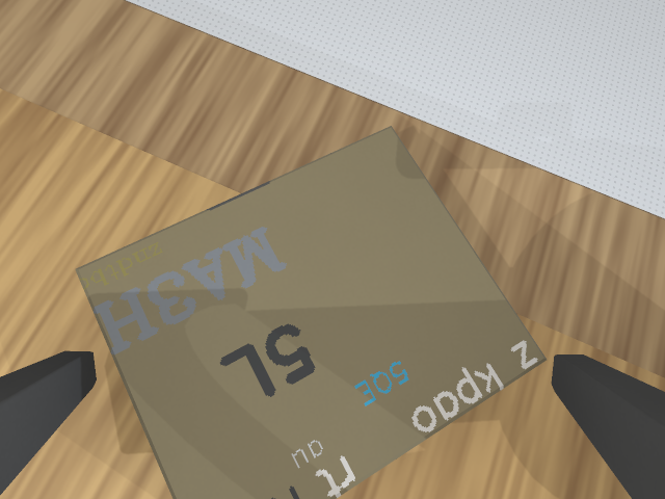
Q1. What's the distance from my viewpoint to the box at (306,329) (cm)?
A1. 9.9

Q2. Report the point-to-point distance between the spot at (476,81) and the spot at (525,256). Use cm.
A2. 116.4

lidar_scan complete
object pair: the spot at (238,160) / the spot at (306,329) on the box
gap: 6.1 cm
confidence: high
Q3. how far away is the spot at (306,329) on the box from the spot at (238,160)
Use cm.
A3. 6.1

